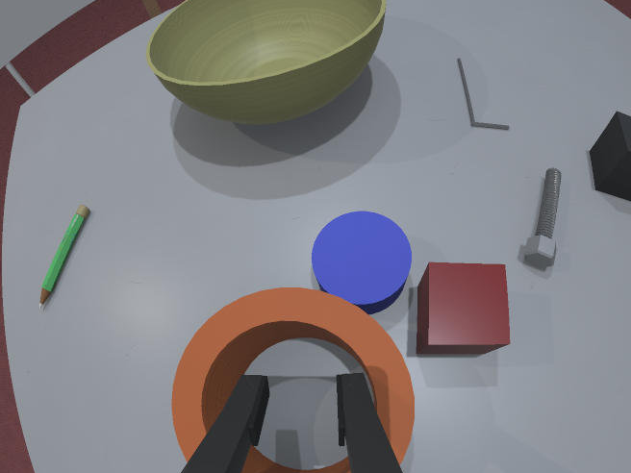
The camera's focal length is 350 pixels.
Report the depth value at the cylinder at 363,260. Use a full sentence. The cylinder at 363,260 has a depth from the camera of 18.2 cm.
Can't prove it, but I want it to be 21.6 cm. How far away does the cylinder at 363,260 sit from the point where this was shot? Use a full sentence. The range from the camera to the cylinder at 363,260 is 18.2 cm.
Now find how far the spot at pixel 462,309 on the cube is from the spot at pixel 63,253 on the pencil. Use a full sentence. Measured point to point, the spot at pixel 63,253 on the pencil and the spot at pixel 462,309 on the cube are 28.4 cm apart.
